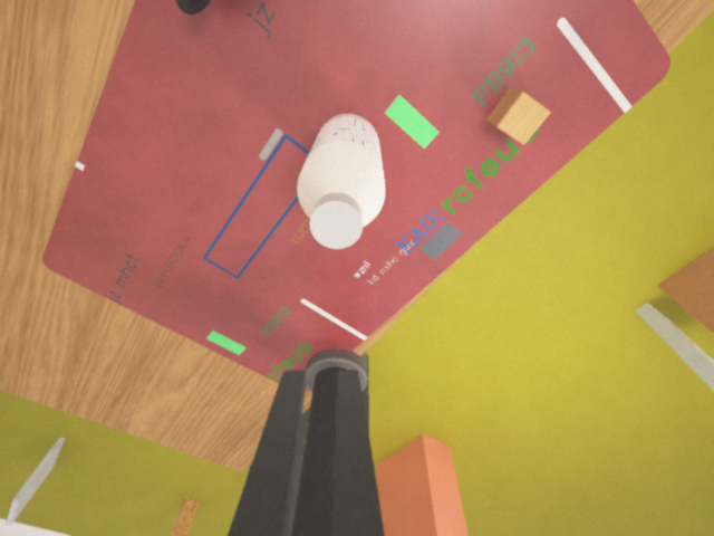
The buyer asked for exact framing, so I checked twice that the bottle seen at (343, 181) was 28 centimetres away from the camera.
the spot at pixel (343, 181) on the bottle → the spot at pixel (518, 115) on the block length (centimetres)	24
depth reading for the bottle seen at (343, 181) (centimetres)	28
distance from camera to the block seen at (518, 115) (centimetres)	39
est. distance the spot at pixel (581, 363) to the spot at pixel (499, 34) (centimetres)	264
